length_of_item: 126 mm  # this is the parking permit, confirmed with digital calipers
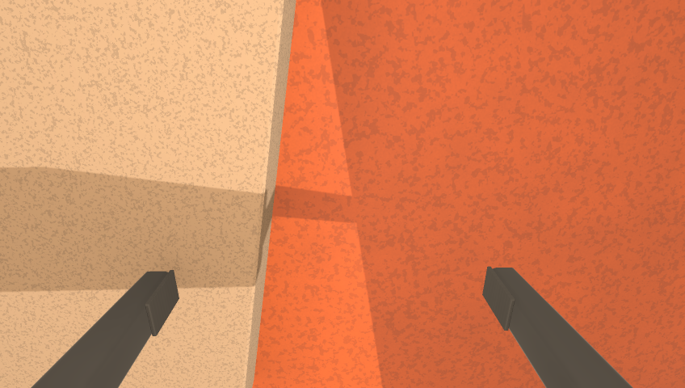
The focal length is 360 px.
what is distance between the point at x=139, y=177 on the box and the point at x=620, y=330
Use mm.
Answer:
210
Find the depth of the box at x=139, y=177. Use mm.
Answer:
100
